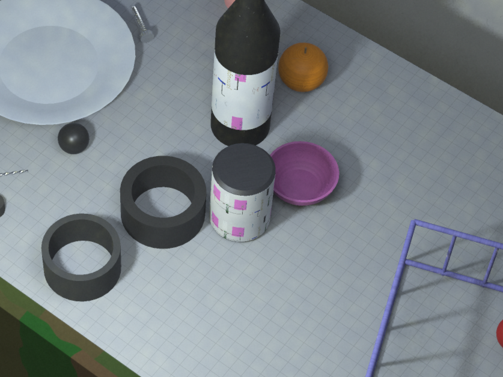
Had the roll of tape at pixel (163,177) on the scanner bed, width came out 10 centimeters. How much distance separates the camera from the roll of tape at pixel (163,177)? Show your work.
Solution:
Real size = 10.0 cm (as stated)
Edges: (120, 202), (205, 202)
Apparent size = 205 - 120 = 85 px
Focal length ≈ 1500 px
Depth = focal length × real size / apparent size = 1500 × 10.0 / 85 = 176.5 cm
